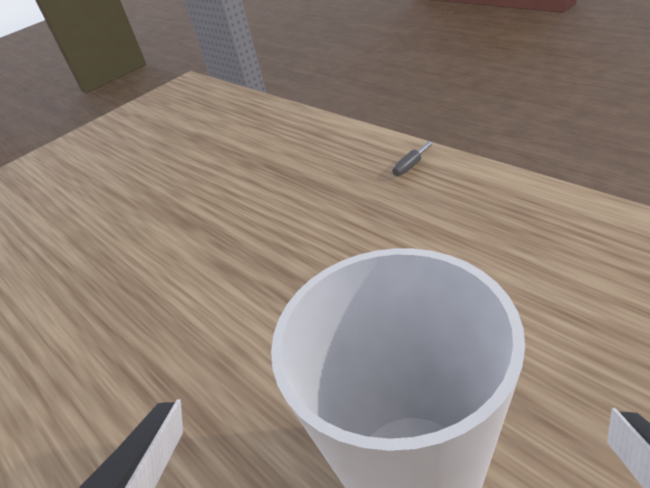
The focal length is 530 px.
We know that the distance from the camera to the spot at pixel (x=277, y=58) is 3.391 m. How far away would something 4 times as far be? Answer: That comes to 13.564 m.
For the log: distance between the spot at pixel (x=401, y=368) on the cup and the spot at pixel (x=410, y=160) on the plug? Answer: Straight line: 0.254 m.
